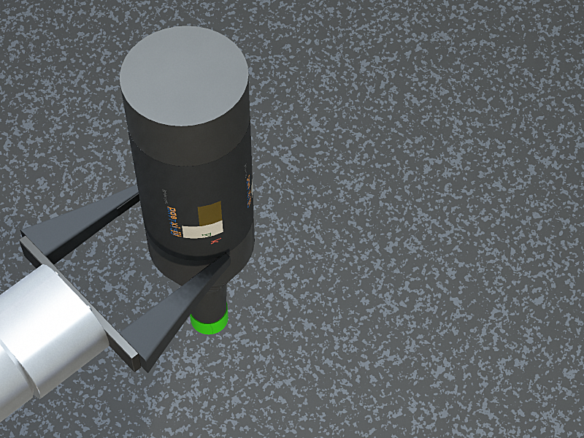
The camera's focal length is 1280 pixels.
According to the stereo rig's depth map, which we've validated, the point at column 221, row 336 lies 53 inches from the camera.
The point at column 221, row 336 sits 53 inches from the camera.
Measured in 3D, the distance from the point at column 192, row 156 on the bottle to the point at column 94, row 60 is 37 inches.
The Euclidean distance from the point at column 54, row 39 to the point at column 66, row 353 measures 37 inches.
